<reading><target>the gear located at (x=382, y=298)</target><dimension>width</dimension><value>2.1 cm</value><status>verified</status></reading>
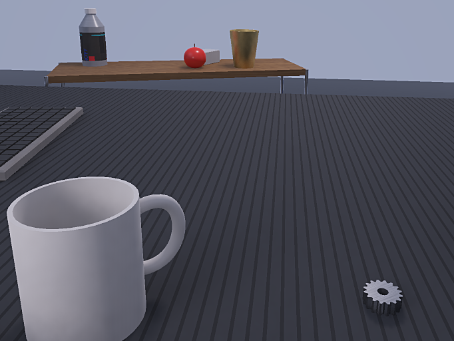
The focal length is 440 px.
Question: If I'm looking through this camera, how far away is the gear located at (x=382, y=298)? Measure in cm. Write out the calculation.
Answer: True size = 2.1 cm (given)
Edge pixels: (363, 296), (401, 300)
Apparent size = sqrt((401 - 363)**2 + (300 - 296)**2) = 38 px
Distance from the camera = focal length * true size / apparent size = 440 * 2.1 / 38 = 24.3 cm
